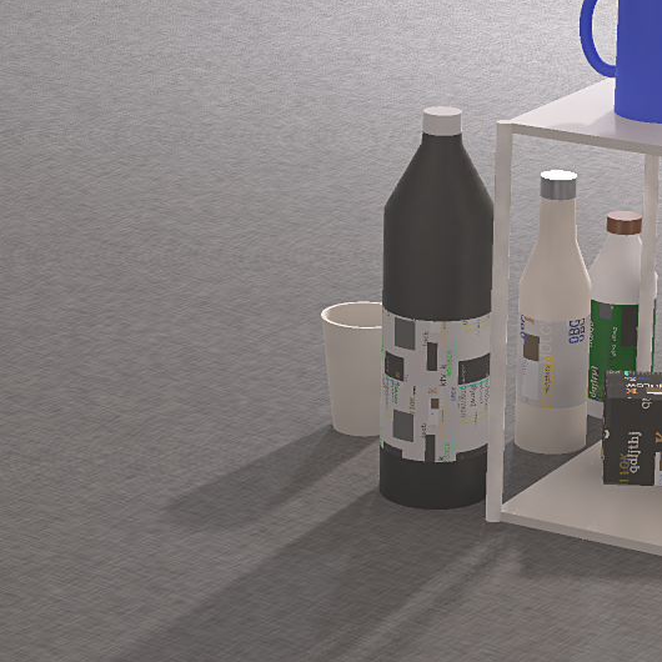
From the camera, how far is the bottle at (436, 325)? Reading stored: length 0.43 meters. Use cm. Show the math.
Physical span ≈ 43.0 cm (as stated)
Edges: (433, 509), (441, 107)
Span in pixels = √((441 - 433)² + (509 - 107)²) = 402 px
Focal length ≈ 3030 px
Distance = focal length · physical span / span in pixels = 3030 · 43.0 / 402 = 324.1 cm
